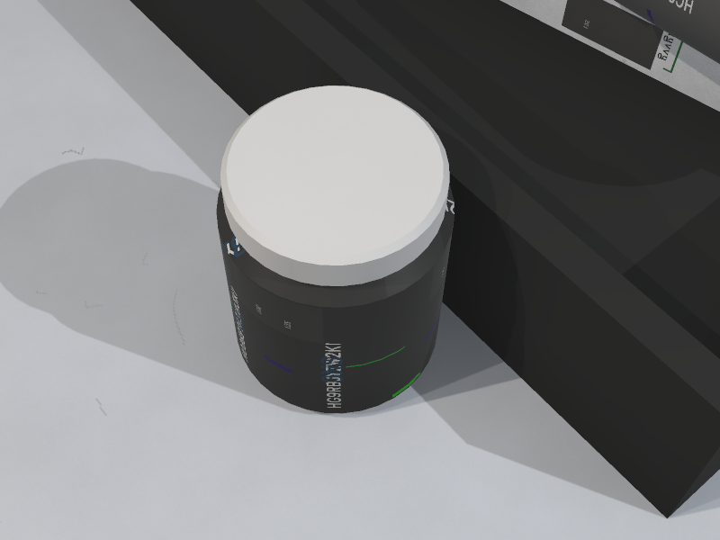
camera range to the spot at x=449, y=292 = 40 cm.
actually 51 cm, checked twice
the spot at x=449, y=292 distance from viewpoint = 51 cm.
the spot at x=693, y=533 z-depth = 46 cm.
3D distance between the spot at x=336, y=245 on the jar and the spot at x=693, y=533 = 21 cm.
